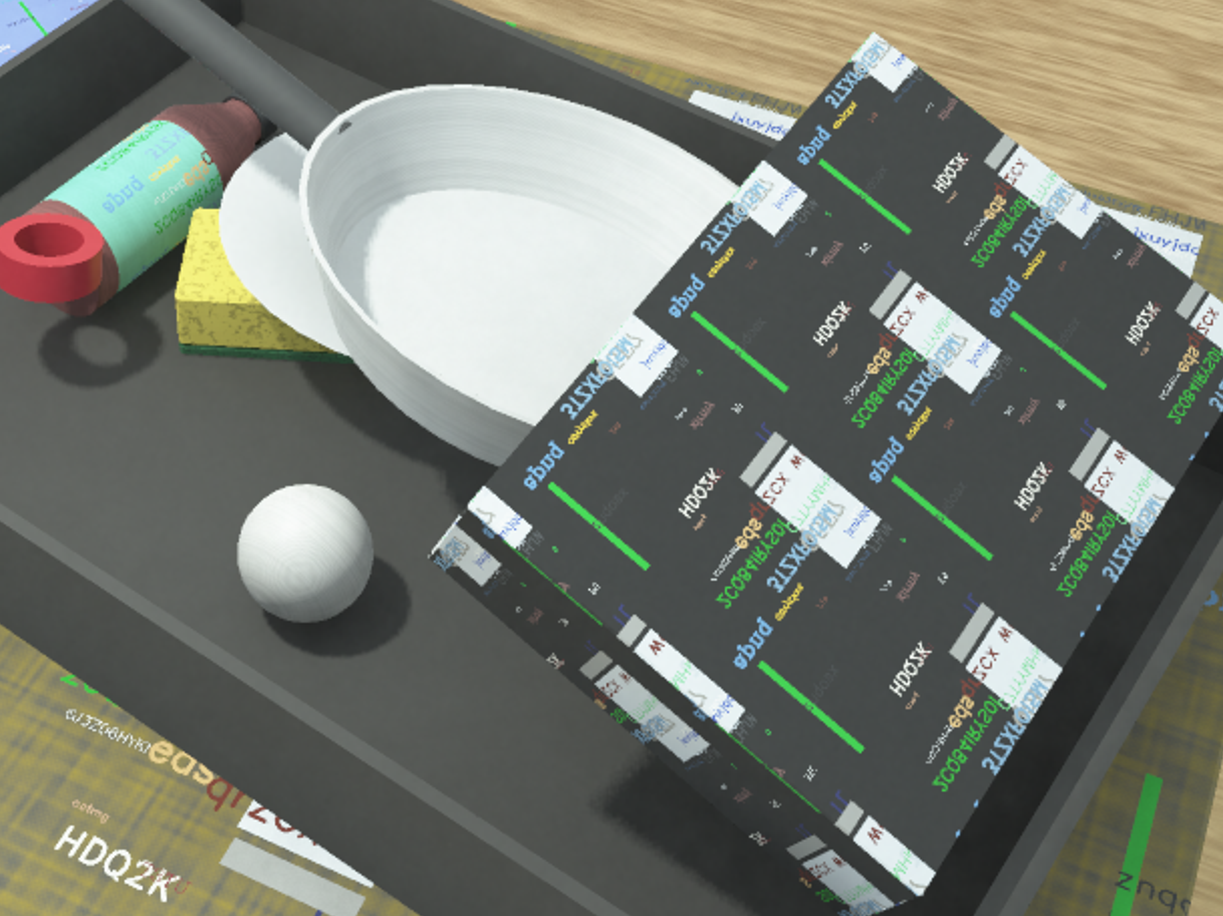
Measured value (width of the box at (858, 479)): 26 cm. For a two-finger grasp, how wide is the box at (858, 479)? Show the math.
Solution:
Real size = 26.0 cm (given)
No estimate is needed, so the answer is 26.0 cm.
